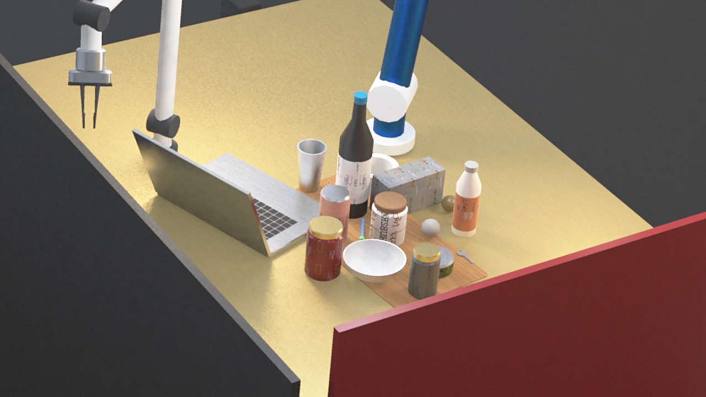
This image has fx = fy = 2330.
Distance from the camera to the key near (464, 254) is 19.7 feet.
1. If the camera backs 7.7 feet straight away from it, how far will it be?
That would be 27.4 feet.
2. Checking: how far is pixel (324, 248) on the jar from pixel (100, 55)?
It comes to 2.4 feet.
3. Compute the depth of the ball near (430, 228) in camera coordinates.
That's 19.8 feet.
